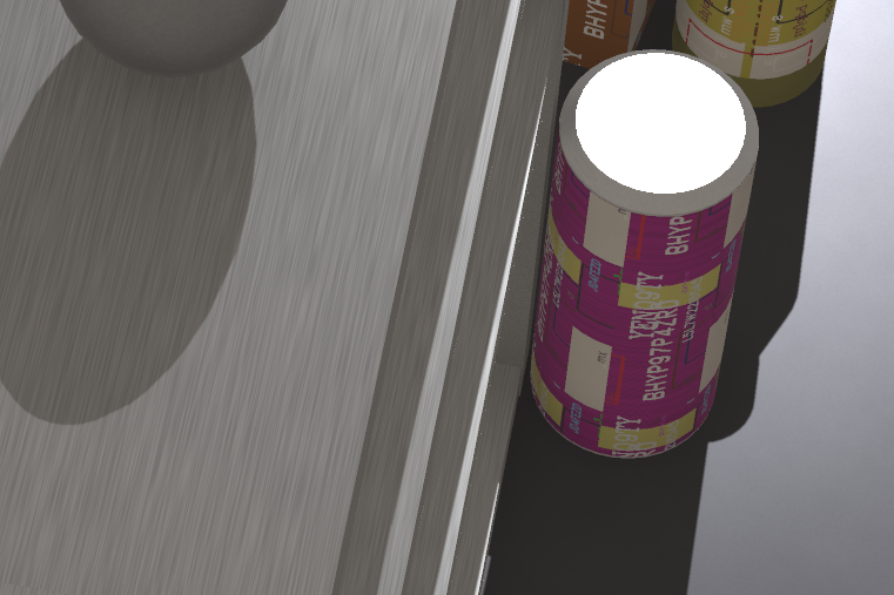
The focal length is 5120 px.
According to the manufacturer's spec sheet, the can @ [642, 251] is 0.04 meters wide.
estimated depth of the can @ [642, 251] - 1.05 meters
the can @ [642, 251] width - 0.04 meters
